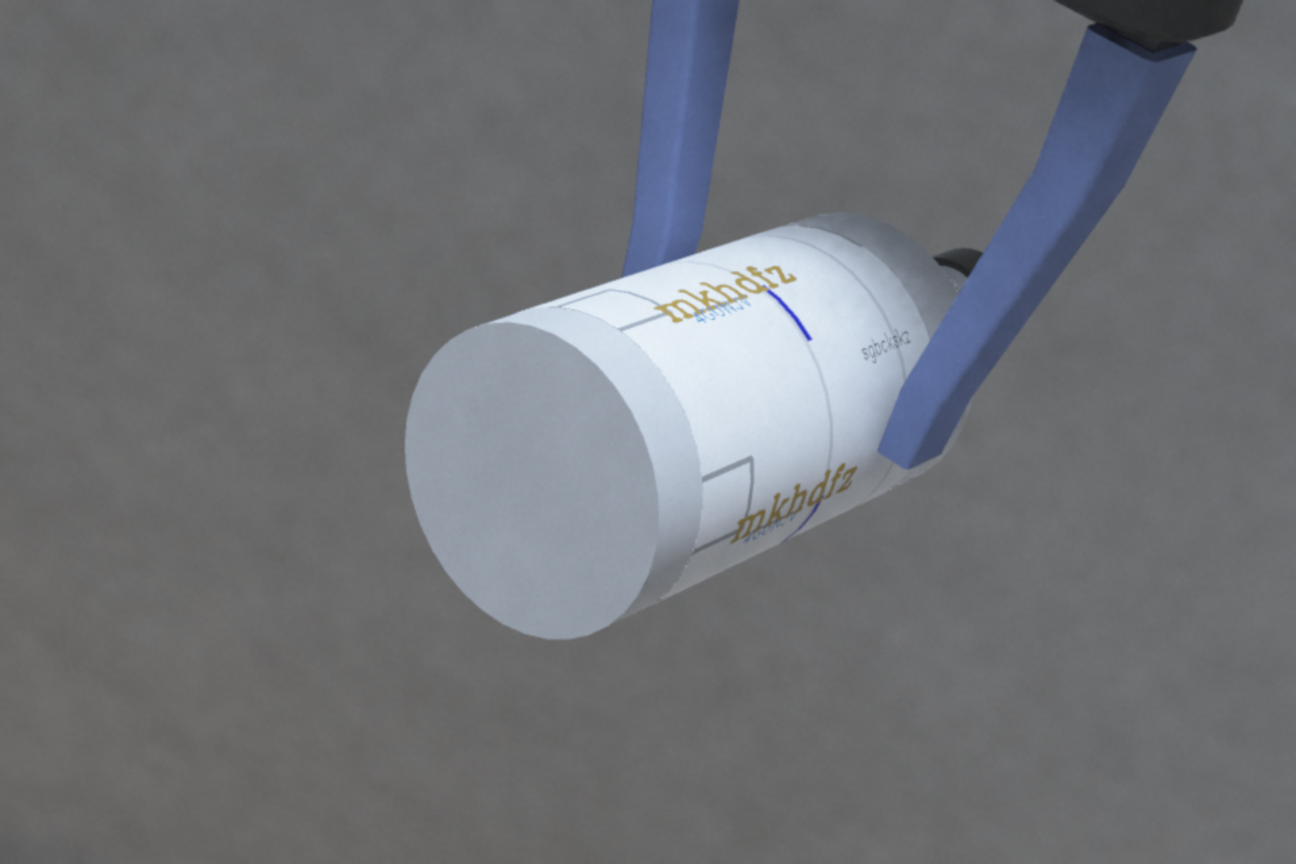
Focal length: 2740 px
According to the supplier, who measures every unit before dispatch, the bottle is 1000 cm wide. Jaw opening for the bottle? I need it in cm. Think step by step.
1000 cm can't be right, so I'll go by the picture.
Depth ≈ 60.0 cm
Opposite edges: (660, 266), (756, 553)
Apparent span = √((756 - 660)² + (553 - 266)²) = 303 px
Physical span = depth · apparent span / focal length = 60.0 · 303 / 2740 = 6.6 cm
